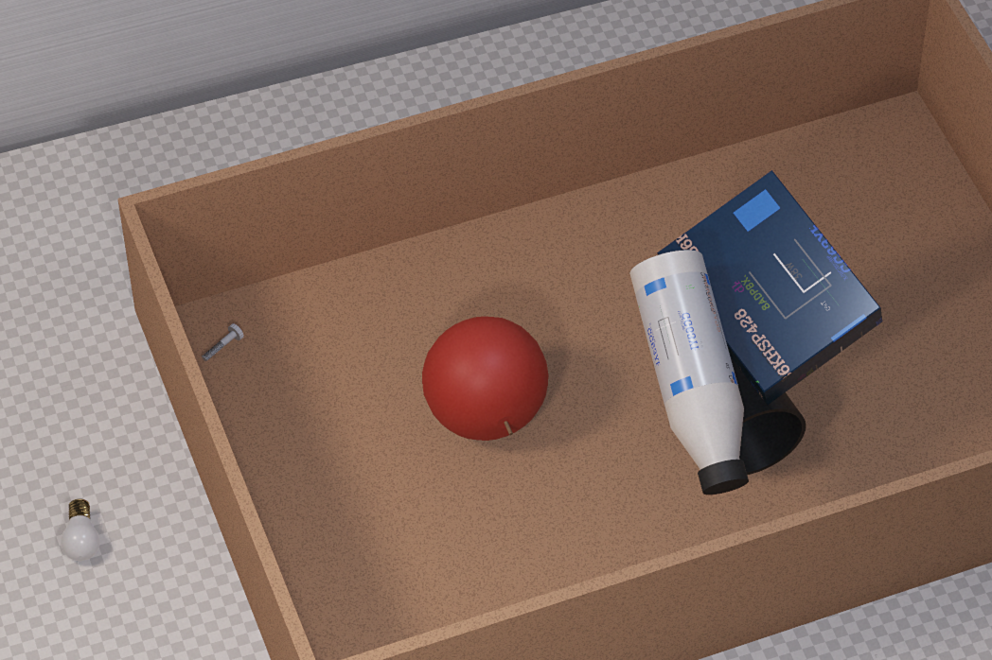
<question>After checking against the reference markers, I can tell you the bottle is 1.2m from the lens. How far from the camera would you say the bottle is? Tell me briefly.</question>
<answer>The depth is 1.2m.</answer>
